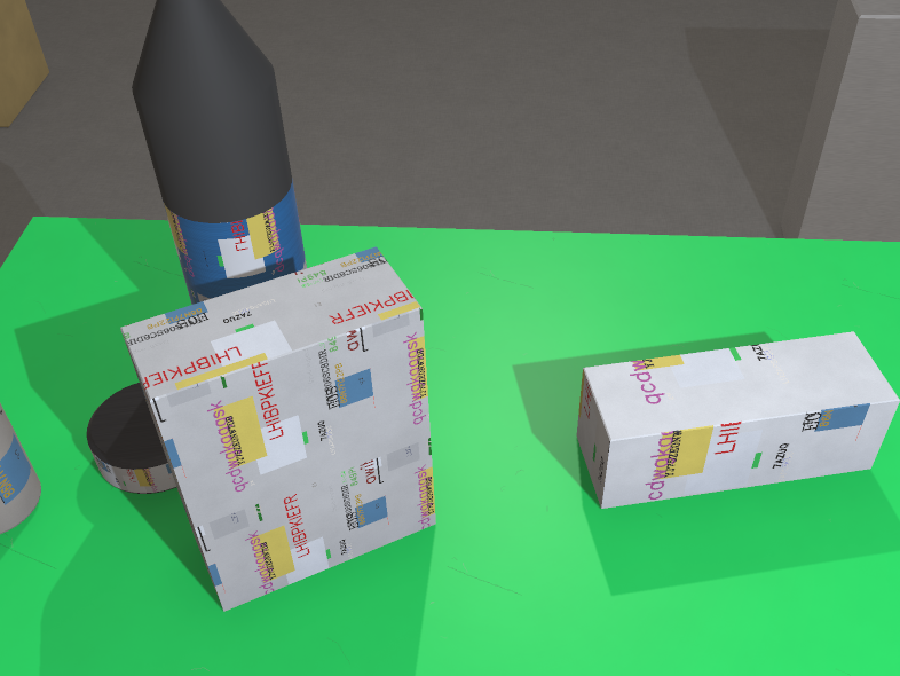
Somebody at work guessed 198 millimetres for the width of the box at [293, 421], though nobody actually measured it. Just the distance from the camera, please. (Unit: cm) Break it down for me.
True size ≈ 14.8 cm
Edges: (170, 470), (426, 379)
Apparent size = √((426 − 170)² + (470 − 379)²) = 272 px
Focal length ≈ 990 px
Depth = focal length × true size ÷ apparent size = 990 × 14.8 ÷ 272 = 53.9 cm
